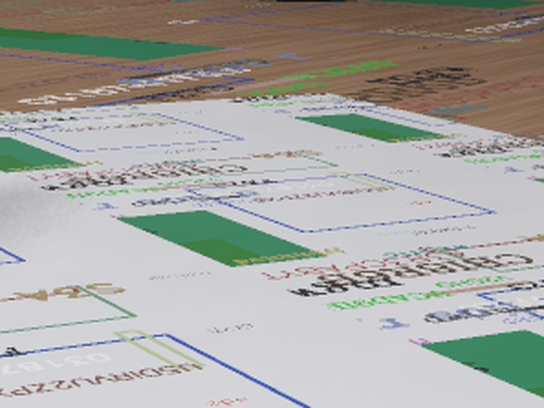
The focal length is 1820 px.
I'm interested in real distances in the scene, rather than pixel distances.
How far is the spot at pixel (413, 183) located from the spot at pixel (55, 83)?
roughly 0.175 m

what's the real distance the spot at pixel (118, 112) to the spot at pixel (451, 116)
roughly 0.084 m

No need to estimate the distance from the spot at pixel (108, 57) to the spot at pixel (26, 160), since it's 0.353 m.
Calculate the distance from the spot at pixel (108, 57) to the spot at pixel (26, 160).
0.353 m

